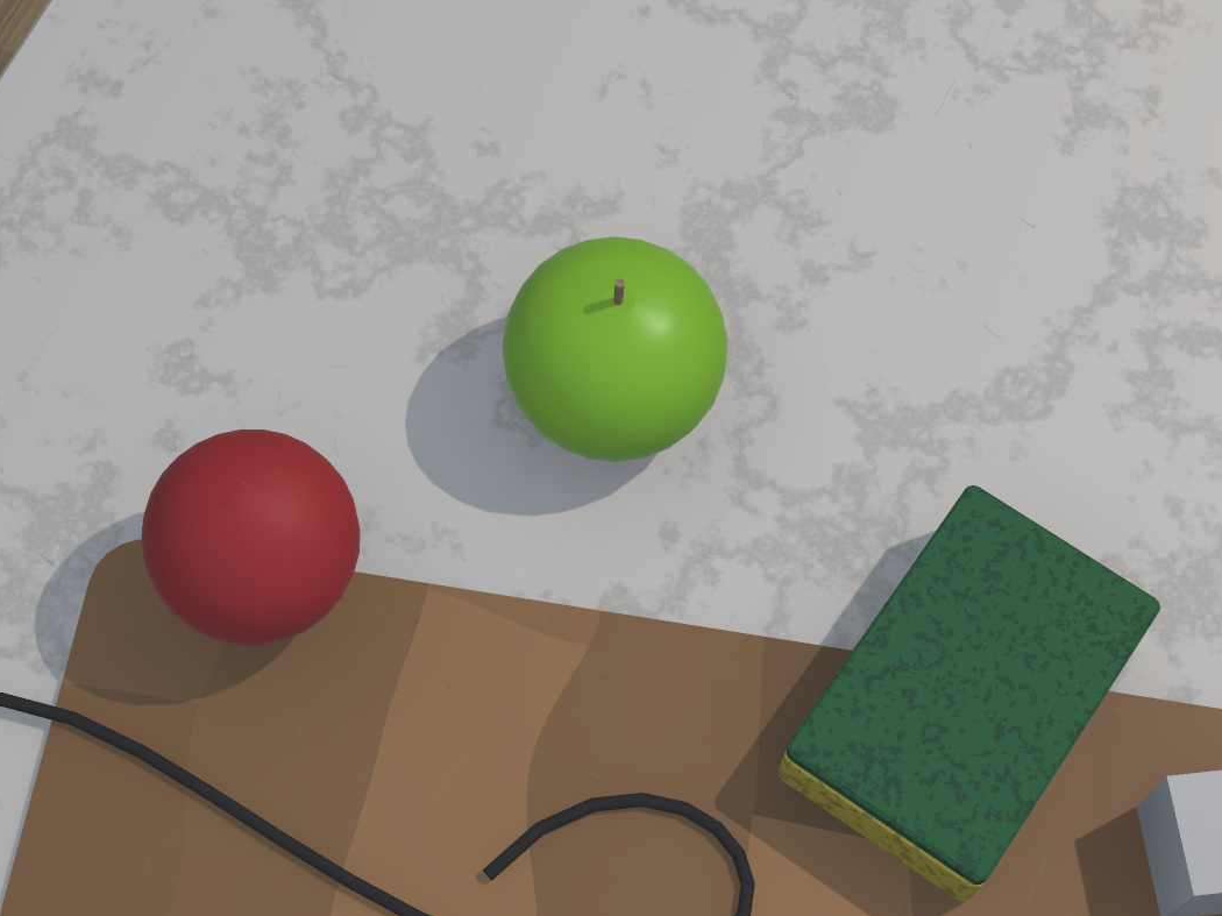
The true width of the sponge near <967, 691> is 5.9cm.
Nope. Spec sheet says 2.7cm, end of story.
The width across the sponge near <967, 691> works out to 2.7cm.
